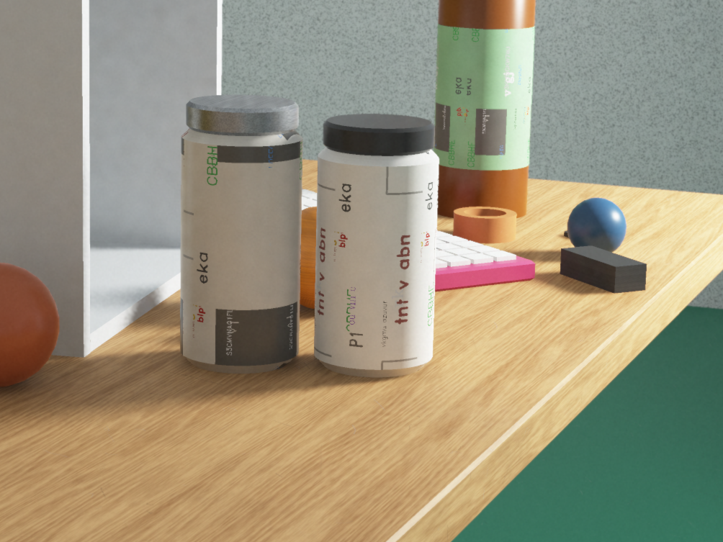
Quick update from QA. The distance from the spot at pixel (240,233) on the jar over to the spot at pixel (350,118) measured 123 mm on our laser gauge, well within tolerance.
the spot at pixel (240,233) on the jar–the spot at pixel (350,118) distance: 123 mm
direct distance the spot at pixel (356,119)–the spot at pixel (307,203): 573 mm
